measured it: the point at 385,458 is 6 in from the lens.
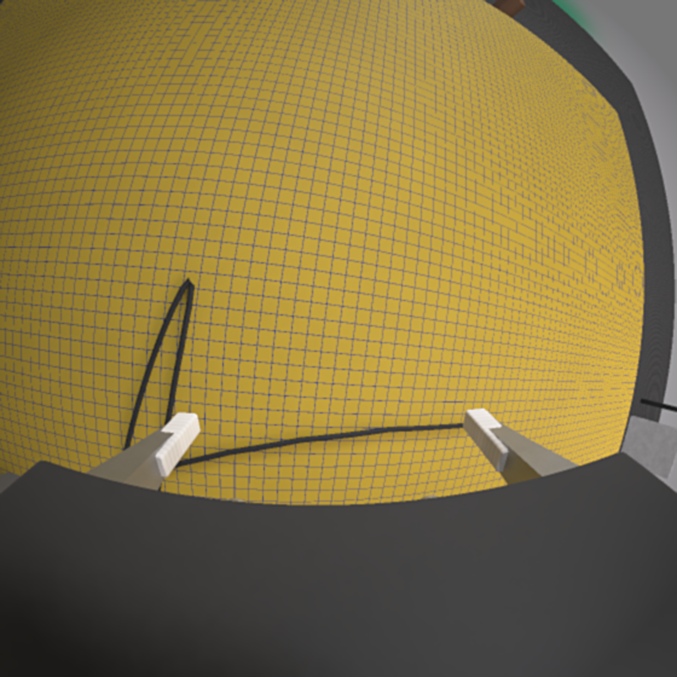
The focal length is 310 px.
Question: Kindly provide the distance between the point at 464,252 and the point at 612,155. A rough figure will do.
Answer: Approx. 12 in.

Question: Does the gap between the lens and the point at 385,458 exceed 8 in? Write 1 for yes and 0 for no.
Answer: 0

